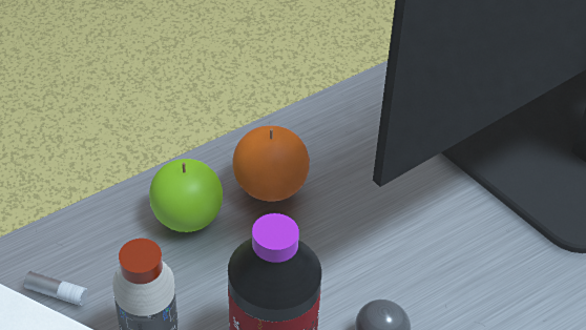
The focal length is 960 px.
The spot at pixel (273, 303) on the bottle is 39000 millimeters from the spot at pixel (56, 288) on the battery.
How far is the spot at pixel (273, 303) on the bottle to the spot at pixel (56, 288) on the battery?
About 199 millimeters, going by the photo. Is 39000 millimeters a typo?
